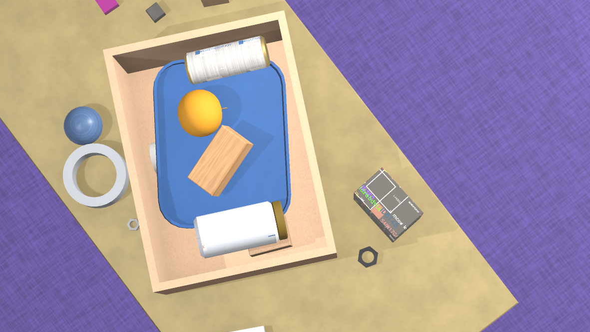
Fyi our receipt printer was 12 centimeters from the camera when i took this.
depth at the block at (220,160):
306 centimeters.
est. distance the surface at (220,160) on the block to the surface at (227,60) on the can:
16 centimeters.
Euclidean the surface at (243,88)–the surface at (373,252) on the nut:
36 centimeters.
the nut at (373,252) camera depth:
320 centimeters.
